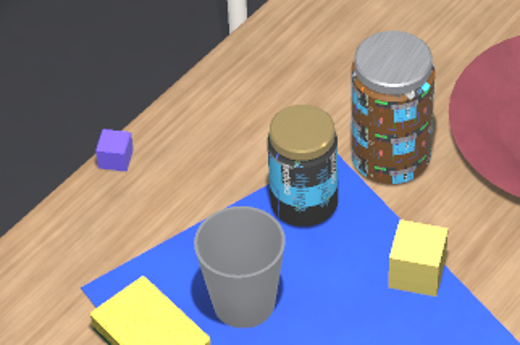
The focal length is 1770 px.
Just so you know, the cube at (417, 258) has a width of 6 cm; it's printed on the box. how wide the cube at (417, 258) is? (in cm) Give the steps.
Actual span ≈ 6.0 cm (from the question)
So the width is 6.0 cm.
